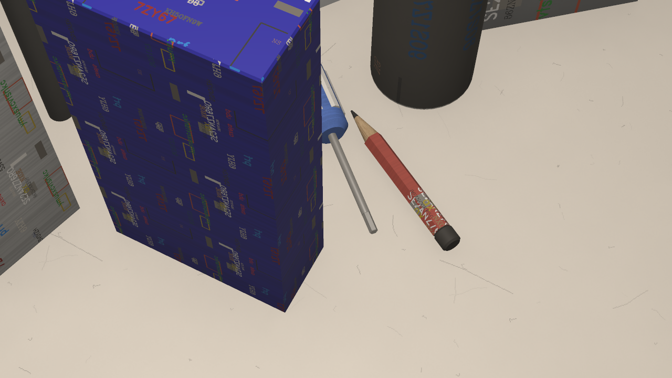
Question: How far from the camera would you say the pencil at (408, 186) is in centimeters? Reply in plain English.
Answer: The pencil at (408, 186) sits 47.6 centimeters from the camera.

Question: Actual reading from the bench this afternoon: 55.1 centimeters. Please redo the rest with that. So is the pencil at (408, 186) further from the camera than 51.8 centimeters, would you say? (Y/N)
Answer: Y

